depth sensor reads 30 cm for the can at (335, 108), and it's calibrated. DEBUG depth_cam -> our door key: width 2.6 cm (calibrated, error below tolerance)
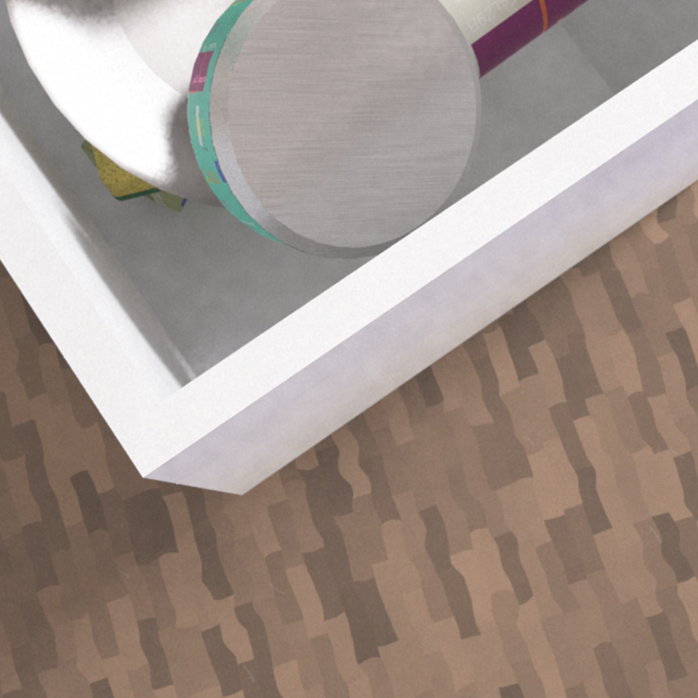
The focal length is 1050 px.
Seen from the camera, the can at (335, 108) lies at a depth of 30 cm.
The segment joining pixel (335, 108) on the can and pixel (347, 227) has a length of 3.5 cm.
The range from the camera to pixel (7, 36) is 50.1 cm.
